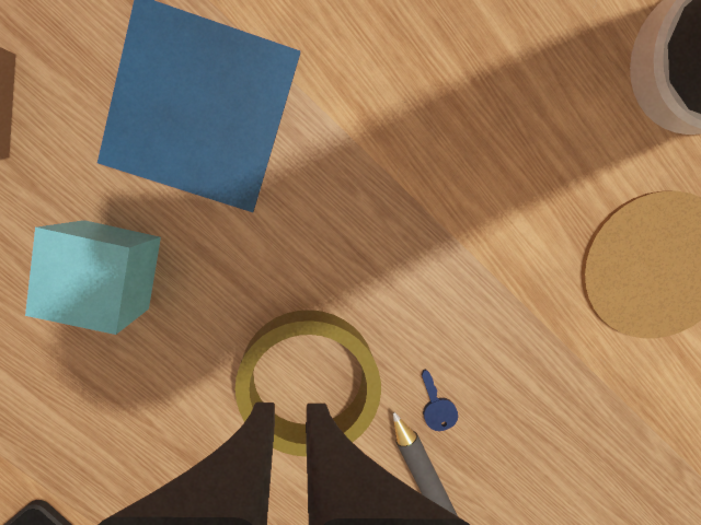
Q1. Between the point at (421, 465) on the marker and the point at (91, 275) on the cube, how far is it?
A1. ~24.5 centimetres

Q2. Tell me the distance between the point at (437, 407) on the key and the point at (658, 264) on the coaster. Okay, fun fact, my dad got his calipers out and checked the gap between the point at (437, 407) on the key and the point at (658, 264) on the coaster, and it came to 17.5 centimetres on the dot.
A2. 17.5 centimetres

